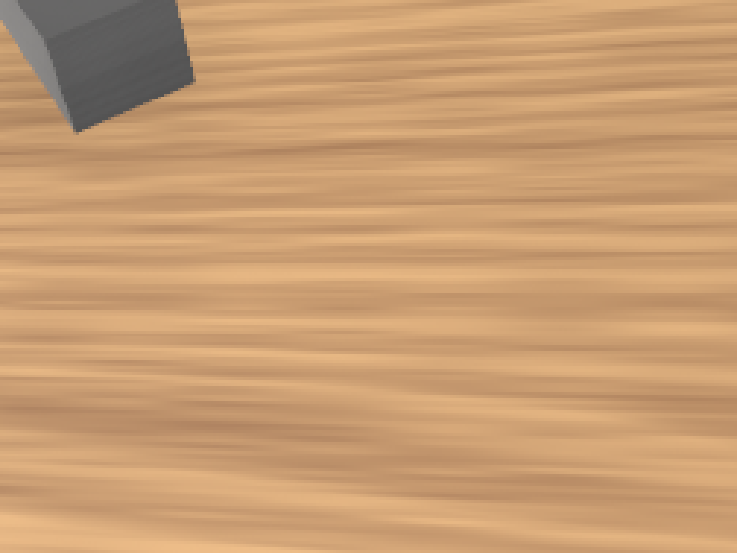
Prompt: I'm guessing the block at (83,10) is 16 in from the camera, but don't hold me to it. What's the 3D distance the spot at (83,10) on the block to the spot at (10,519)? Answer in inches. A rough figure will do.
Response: 6

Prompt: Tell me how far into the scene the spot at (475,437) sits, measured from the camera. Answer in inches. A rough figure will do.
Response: 9

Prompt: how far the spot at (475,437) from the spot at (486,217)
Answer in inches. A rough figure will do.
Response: 3

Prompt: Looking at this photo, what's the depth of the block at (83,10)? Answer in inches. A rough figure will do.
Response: 13

